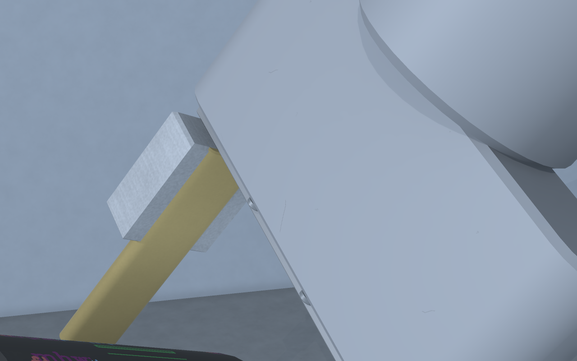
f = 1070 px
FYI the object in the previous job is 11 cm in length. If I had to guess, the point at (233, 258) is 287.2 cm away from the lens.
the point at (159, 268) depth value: 34.1 cm
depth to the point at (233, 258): 343.5 cm
